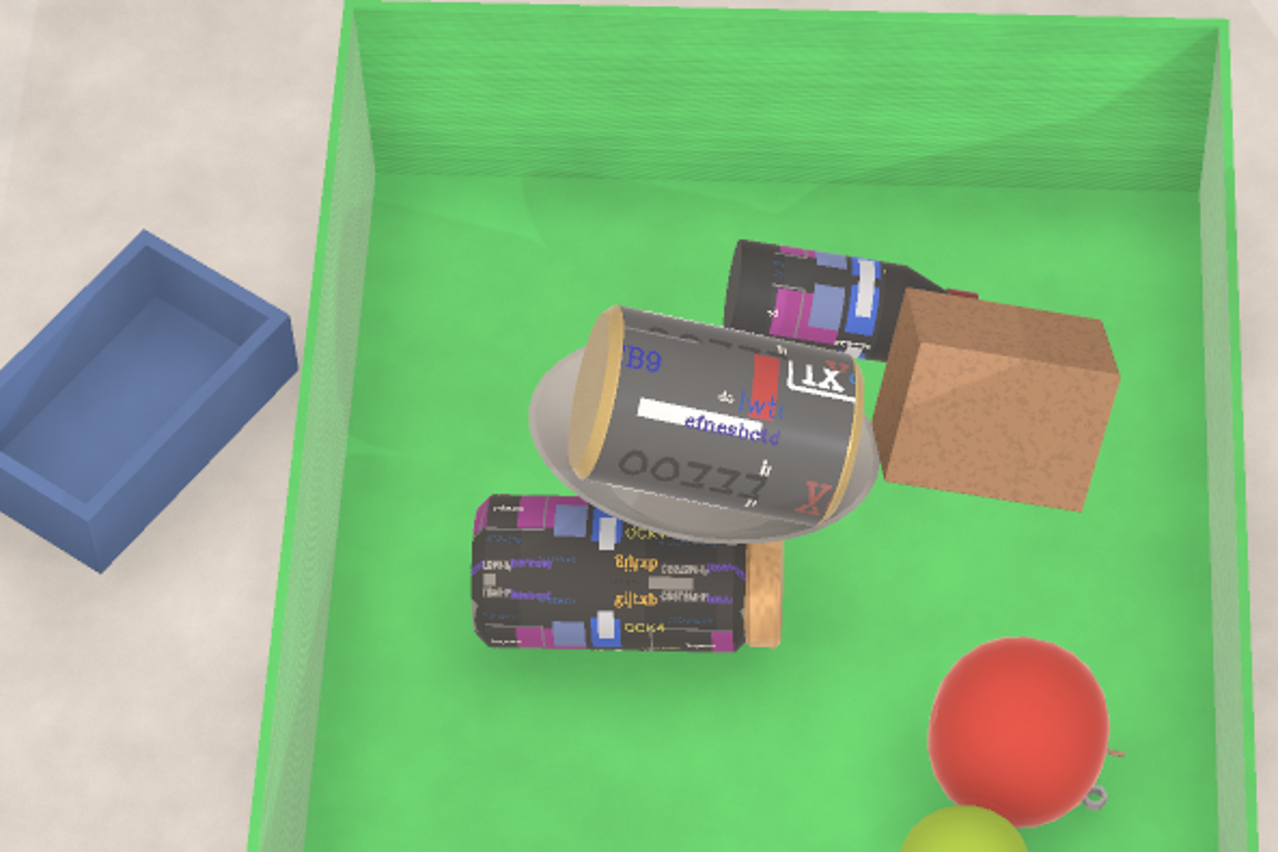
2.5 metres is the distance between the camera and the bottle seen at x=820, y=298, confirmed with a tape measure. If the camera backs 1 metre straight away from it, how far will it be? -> 3.5 metres
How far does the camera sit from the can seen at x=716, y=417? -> approx. 2.33 metres
